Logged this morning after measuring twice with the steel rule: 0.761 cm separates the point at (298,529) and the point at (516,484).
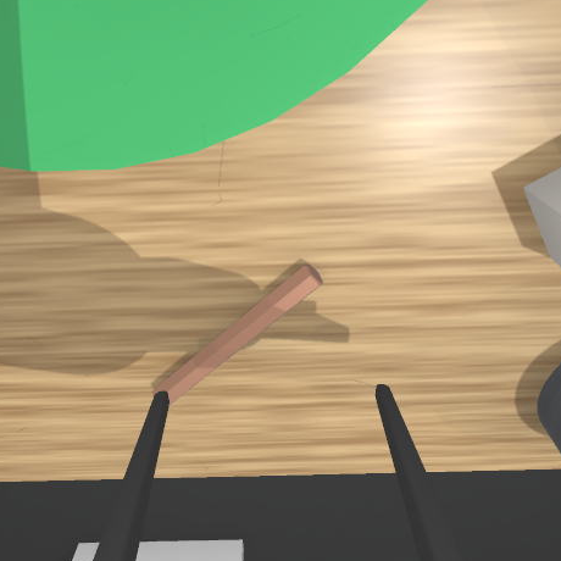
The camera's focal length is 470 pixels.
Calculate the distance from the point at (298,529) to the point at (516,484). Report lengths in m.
0.761 cm can't be right. It looks like about 0.761 metres.

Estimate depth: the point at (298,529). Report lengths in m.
1.68 metres or so.

